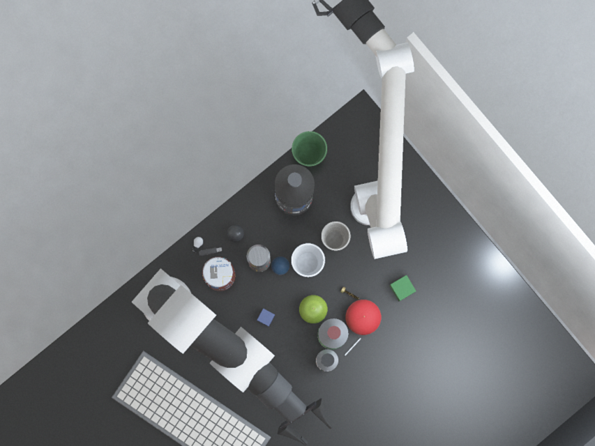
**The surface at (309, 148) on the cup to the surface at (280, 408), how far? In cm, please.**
73

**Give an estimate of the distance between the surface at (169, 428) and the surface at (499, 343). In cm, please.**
79

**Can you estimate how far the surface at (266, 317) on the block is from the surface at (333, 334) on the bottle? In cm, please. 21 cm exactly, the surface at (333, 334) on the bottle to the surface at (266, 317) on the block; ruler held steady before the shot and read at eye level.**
21

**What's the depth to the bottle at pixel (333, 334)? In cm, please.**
345

